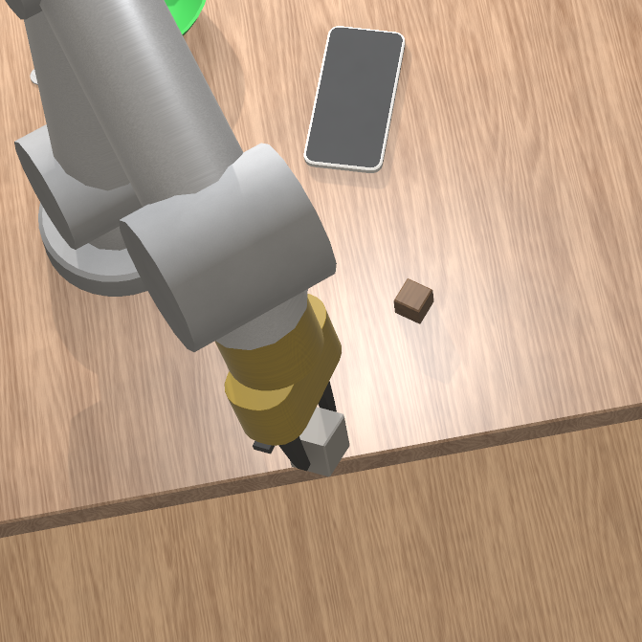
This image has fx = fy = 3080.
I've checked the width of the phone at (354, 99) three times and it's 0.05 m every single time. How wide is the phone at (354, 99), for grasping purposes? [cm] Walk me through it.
Actual span ≈ 5.0 cm (your figure)
There's nothing to calculate: the width is 5.0 cm.
